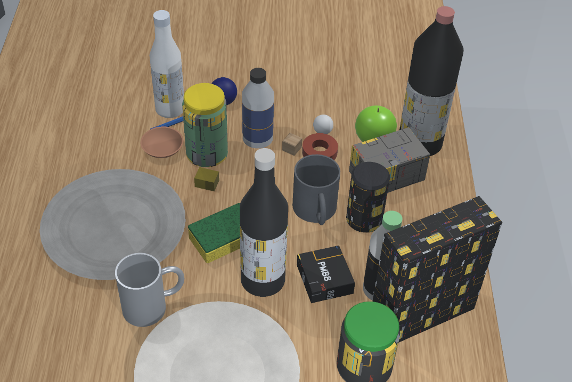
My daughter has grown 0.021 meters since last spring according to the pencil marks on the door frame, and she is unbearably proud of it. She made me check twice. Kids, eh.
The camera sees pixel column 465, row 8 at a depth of 3.1 meters.
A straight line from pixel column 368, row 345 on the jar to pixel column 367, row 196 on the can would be 0.3 meters long.
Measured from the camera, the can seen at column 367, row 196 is 1.5 meters away.
